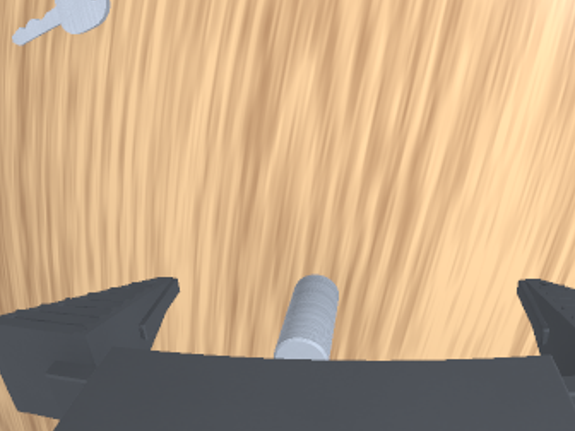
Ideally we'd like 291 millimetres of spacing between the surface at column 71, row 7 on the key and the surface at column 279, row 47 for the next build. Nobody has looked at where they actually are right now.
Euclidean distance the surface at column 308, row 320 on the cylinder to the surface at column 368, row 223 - 45 millimetres
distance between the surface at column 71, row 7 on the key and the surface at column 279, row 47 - 85 millimetres
